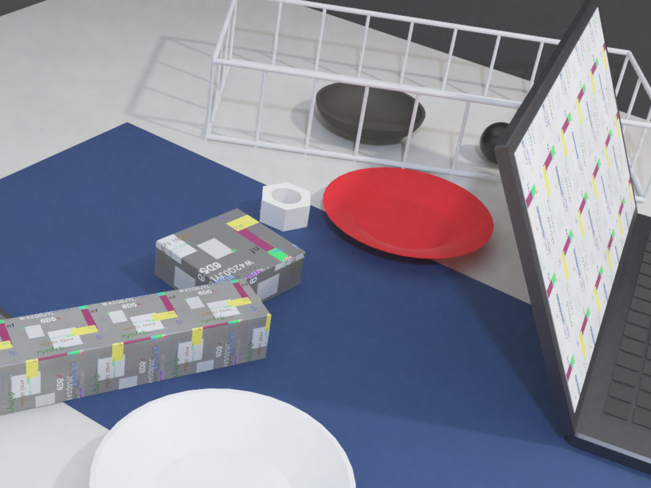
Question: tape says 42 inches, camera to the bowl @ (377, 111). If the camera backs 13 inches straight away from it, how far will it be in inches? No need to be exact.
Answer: 55

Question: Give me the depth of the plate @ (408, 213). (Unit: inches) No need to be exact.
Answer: 36

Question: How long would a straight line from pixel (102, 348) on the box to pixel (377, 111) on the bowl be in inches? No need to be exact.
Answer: 20

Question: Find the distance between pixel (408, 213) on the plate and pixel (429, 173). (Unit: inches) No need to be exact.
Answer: 4

